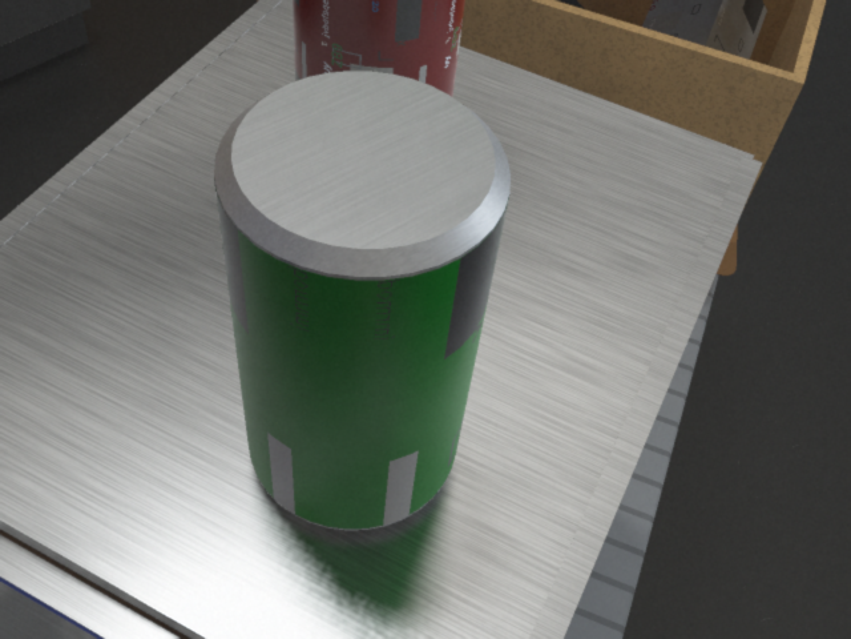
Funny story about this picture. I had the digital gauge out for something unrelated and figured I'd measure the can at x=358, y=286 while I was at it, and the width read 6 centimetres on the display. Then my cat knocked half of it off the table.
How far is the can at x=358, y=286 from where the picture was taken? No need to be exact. 18 centimetres
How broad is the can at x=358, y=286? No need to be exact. 6 centimetres
